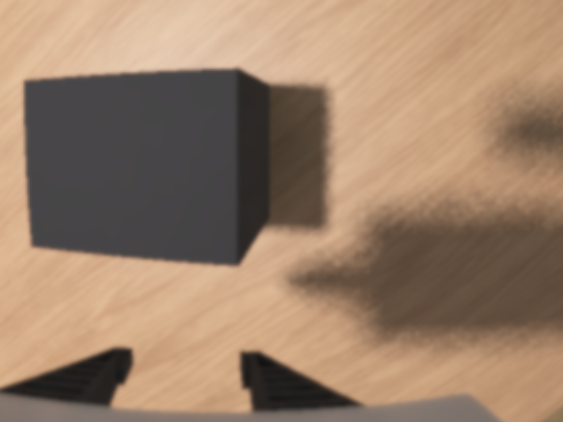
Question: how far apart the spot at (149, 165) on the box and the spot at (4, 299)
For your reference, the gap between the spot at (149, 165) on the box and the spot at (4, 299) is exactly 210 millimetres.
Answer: 210 millimetres.

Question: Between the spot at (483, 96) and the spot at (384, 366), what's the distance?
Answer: Approximately 164 millimetres.

